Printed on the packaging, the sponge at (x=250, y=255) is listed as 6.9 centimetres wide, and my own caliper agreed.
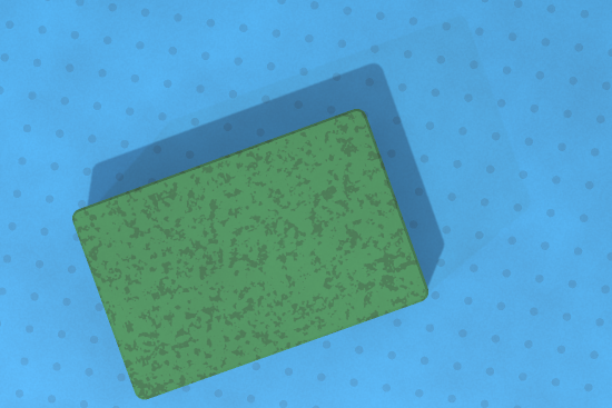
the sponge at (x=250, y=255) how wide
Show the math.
True size = 6.9 cm (as stated)
So the width is 6.9 cm.
